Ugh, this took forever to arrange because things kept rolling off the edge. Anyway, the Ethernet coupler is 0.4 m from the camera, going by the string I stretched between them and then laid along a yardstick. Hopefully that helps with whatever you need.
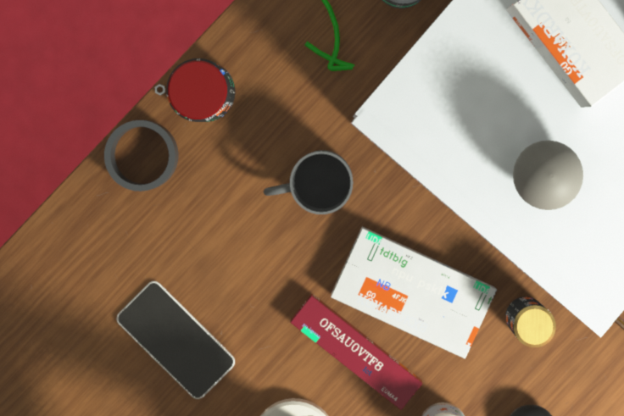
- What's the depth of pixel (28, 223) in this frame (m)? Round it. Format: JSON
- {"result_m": 2.6}
